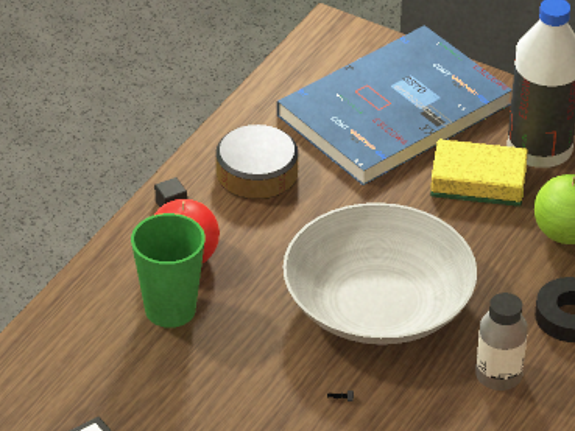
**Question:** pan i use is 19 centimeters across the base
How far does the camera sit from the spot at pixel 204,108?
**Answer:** Its depth is about 364 centimeters.

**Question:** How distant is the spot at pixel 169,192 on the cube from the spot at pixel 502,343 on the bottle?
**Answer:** Approximately 41 centimeters.

